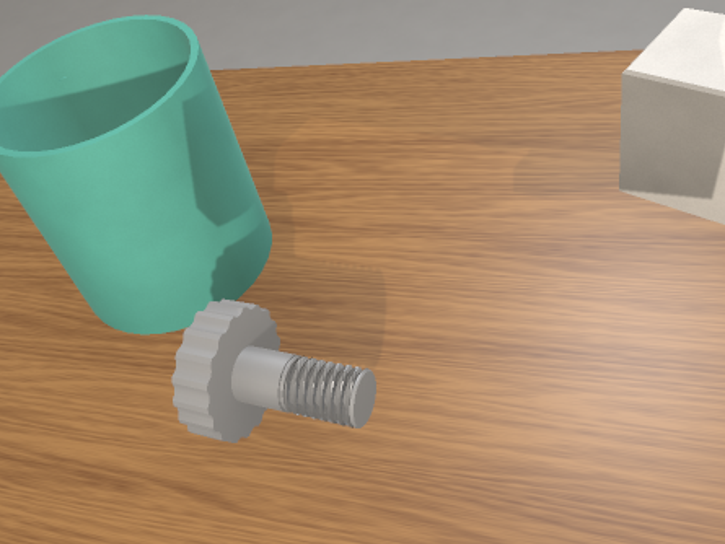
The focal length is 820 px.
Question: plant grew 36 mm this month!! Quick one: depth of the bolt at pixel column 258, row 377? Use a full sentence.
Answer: The camera is separated from the bolt at pixel column 258, row 377 by 265 mm.

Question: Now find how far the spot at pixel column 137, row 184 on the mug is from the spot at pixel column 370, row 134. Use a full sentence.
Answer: The vector from the spot at pixel column 137, row 184 on the mug to the spot at pixel column 370, row 134 has a length of 146 mm.

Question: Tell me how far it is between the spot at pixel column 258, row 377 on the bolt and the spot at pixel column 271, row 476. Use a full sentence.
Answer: The Euclidean distance from the spot at pixel column 258, row 377 on the bolt to the spot at pixel column 271, row 476 measures 37 mm.

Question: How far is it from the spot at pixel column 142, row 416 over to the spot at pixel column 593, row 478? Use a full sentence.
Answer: Taking depth into account, the spot at pixel column 142, row 416 and the spot at pixel column 593, row 478 are 162 mm apart.

